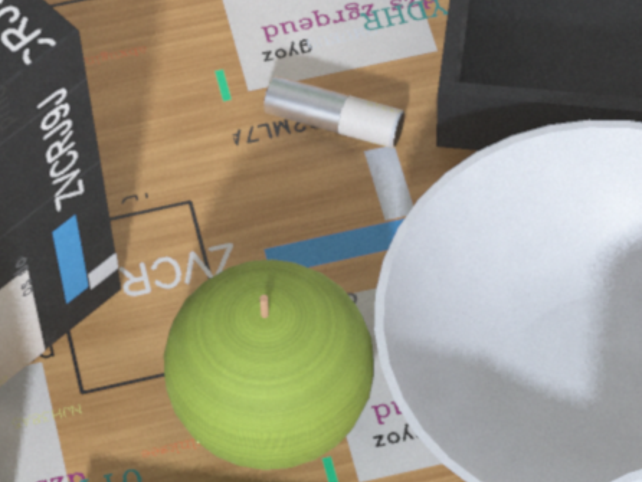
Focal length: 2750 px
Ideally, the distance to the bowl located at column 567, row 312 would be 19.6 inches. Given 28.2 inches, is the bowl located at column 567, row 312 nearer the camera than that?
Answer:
no
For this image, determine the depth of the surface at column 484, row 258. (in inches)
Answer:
The distance from the camera to the surface at column 484, row 258 is 37.6 inches.
